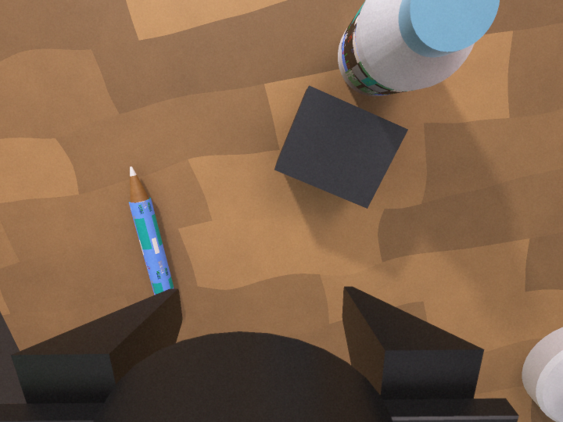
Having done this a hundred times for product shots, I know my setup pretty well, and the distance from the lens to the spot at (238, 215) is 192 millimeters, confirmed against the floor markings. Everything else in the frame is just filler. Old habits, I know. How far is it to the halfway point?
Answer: 96 millimeters
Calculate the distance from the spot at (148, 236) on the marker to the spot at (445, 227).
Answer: 168 millimeters
